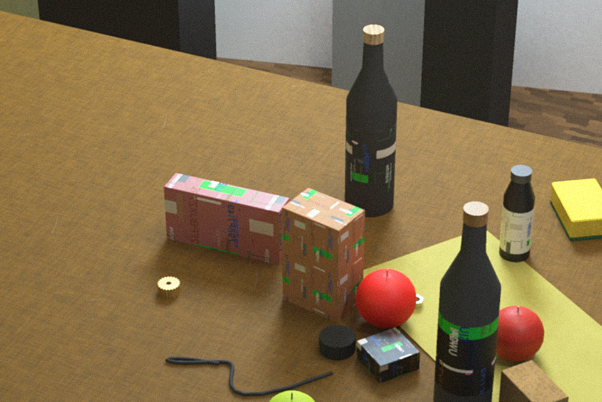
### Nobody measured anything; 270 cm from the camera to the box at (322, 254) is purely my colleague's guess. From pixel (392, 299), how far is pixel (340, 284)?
about 8 cm

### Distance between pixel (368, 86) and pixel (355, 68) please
about 195 cm

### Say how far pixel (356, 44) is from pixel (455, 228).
about 188 cm

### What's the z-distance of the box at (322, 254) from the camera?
about 219 cm

